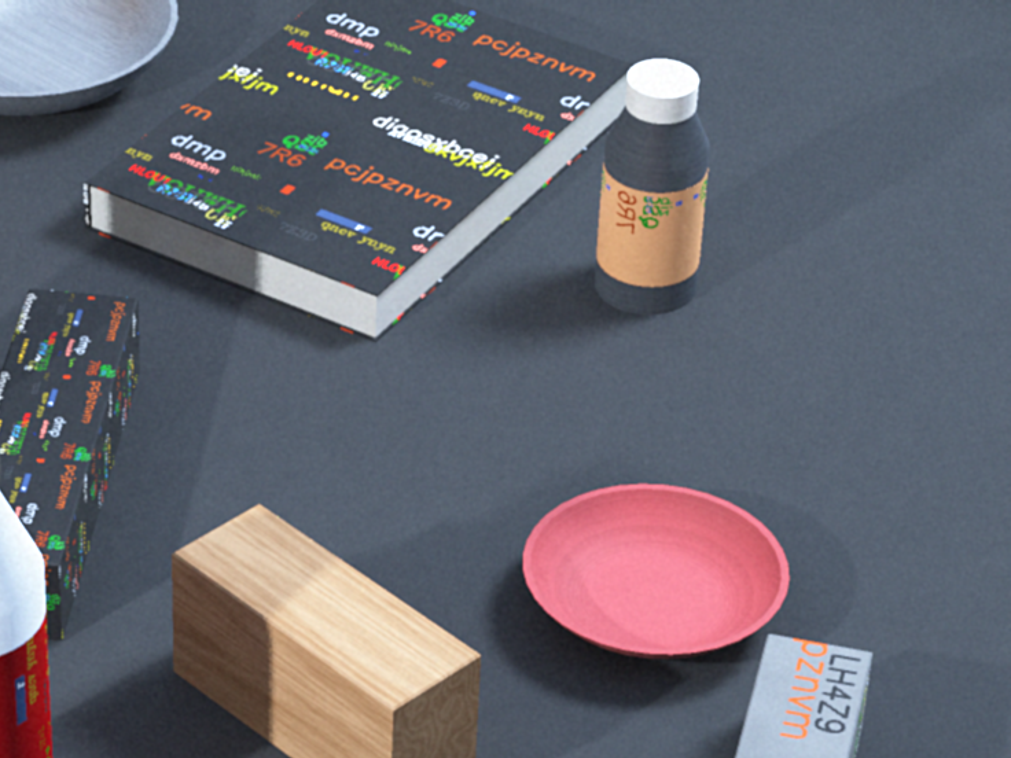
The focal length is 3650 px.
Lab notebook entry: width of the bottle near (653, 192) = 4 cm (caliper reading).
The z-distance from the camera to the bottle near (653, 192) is 139 cm.
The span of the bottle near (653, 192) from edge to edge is 4 cm.
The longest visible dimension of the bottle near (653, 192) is 10 cm.
